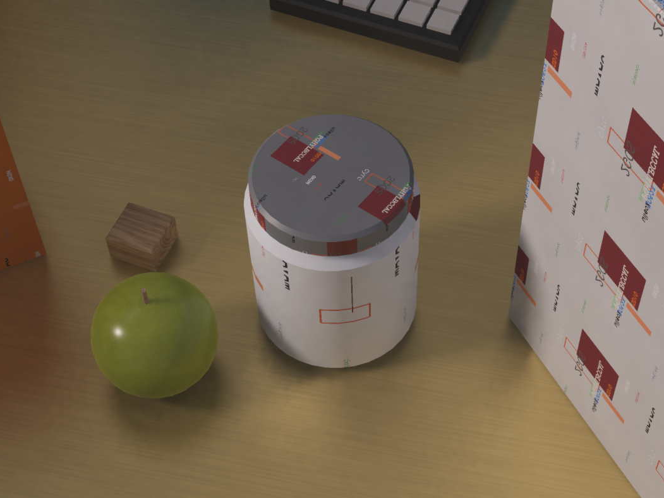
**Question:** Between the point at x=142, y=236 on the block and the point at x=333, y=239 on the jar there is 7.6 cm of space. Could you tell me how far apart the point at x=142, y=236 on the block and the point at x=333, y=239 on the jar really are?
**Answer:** 7.6 cm

